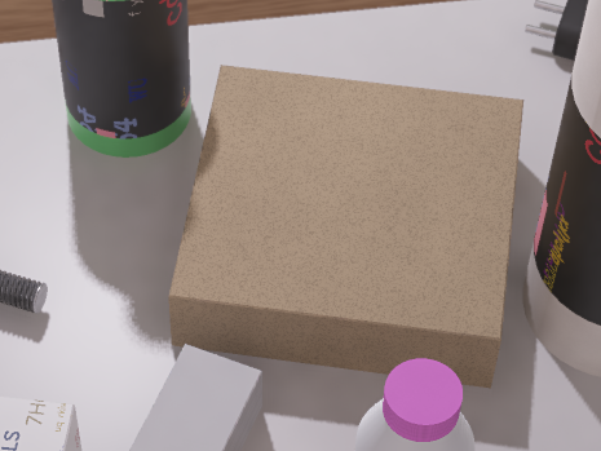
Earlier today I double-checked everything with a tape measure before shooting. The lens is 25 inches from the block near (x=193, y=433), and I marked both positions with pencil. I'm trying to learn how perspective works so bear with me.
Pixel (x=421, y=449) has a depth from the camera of 22 inches.
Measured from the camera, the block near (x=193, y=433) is 25 inches away.
